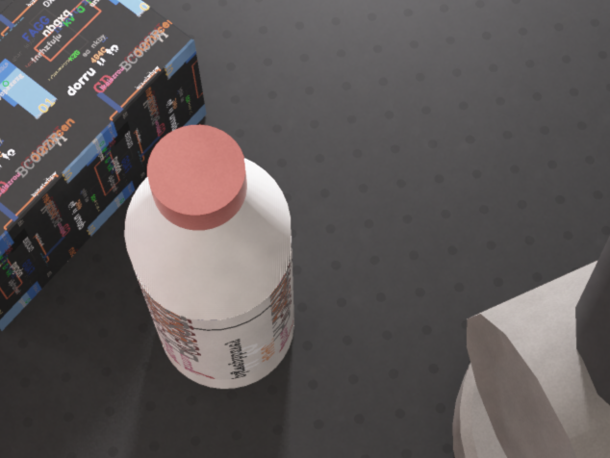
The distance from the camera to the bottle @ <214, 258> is 42 centimeters.
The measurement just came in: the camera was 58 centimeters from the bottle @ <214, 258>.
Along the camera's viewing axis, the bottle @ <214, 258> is 58 centimeters out.
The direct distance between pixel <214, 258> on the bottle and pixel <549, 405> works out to 16 centimeters.
